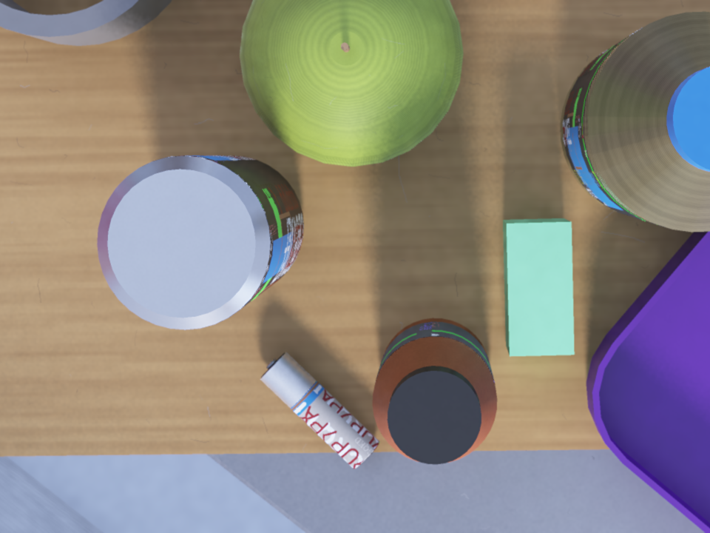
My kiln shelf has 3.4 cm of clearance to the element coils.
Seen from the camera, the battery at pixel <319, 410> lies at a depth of 62.9 cm.
